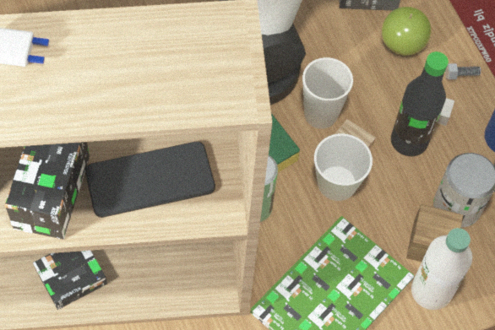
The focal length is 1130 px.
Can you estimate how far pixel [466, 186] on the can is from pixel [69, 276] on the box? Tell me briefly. Estimated: 0.58 metres.
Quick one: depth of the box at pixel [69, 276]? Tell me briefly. Maybe 1.62 metres.
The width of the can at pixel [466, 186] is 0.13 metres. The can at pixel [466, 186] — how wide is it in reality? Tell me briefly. 0.13 metres
